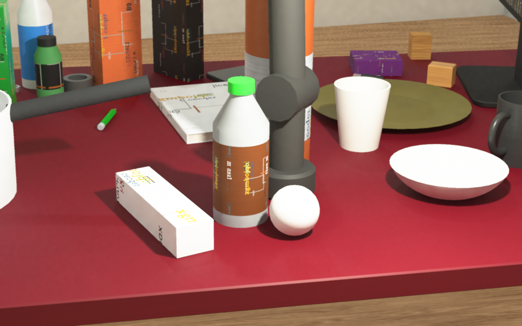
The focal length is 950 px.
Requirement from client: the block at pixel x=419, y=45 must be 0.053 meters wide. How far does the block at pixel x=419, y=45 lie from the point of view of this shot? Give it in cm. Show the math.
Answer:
Real span ≈ 4.3 cm
Edge pixels: (408, 44), (431, 46)
Apparent span = √((431 − 408)² + (46 − 44)²) = 23 px
Depth = focal length × real span ÷ apparent span = 950 × 4.3 ÷ 23 = 177.6 cm
